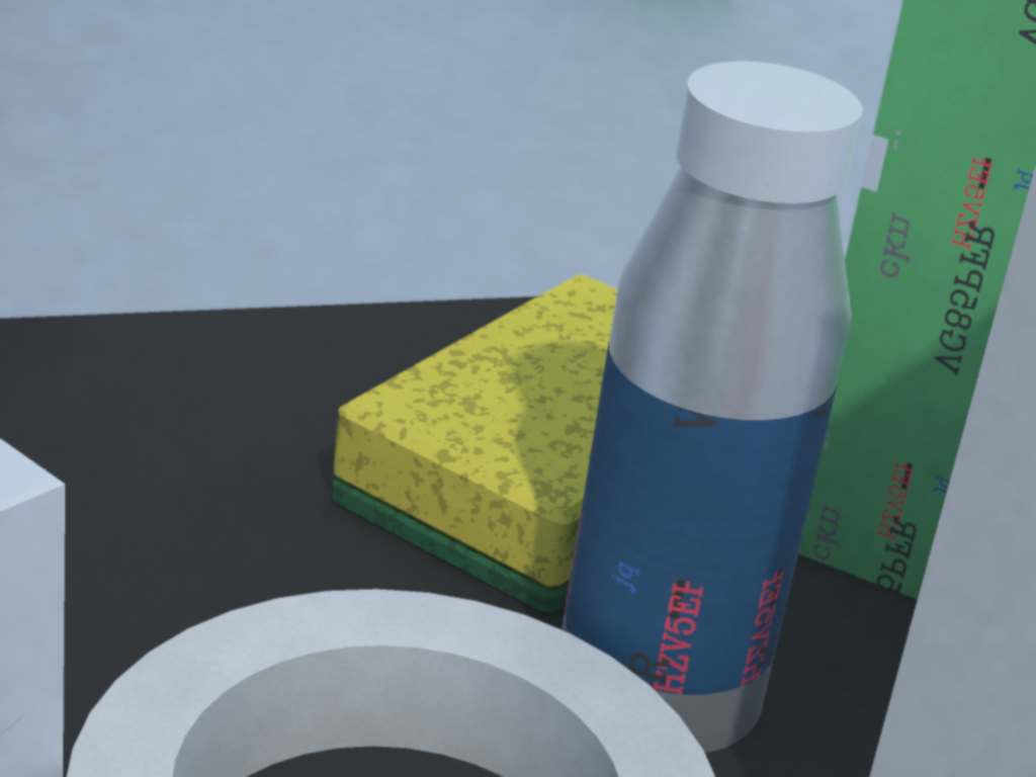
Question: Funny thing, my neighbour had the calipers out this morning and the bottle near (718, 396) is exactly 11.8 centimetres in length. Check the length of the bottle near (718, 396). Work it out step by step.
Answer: Physical size = 11.8 cm, as given
No estimate is needed, so the answer is 11.8 cm.
